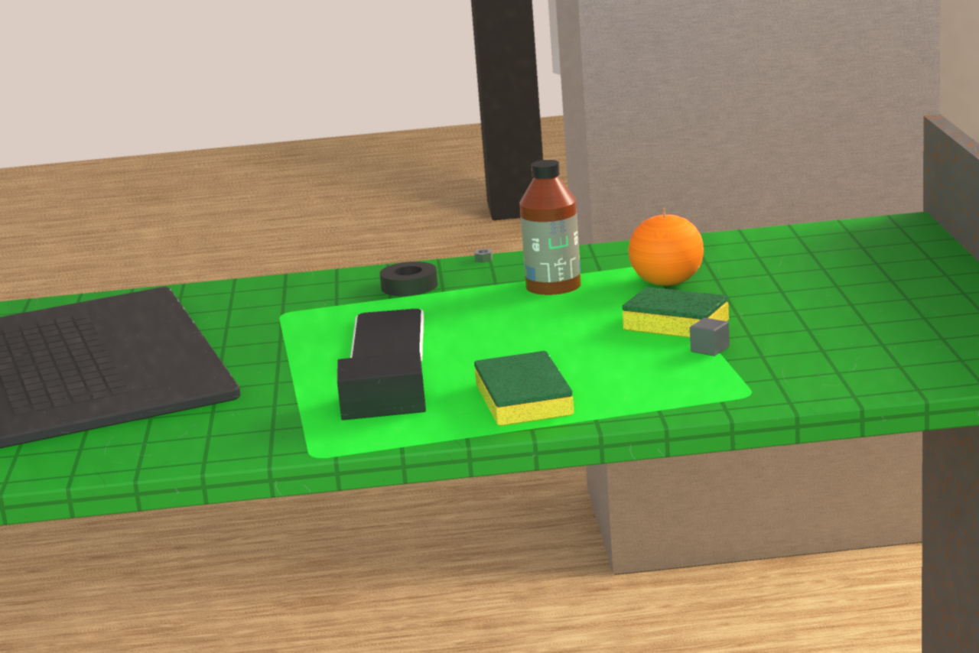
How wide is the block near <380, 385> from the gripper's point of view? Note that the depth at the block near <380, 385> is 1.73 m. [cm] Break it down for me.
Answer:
Depth = 173.0 cm (from the question)
Edge pixels: (338, 389), (422, 381)
Span in pixels = √((422 − 338)² + (389 − 381)²) = 84 px
Focal length ≈ 1860 px
True span = depth × span in pixels ÷ focal length = 173.0 × 84 ÷ 1860 = 7.8 cm
